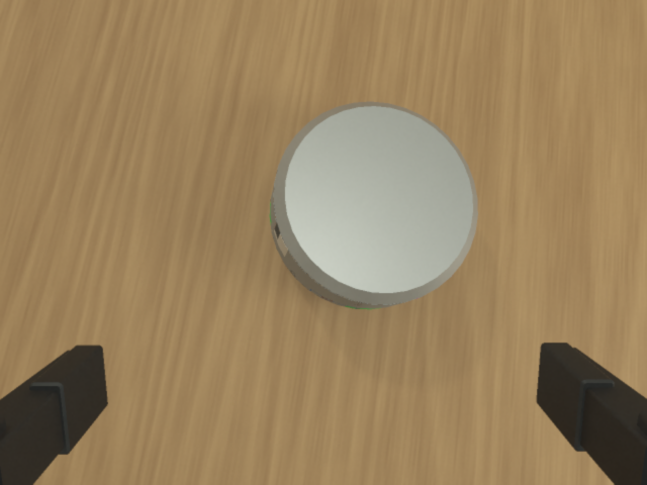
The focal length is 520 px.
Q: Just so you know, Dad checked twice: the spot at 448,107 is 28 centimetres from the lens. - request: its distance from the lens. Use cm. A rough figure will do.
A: 28 centimetres.
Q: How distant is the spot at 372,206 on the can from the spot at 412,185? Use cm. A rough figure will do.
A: 2 centimetres
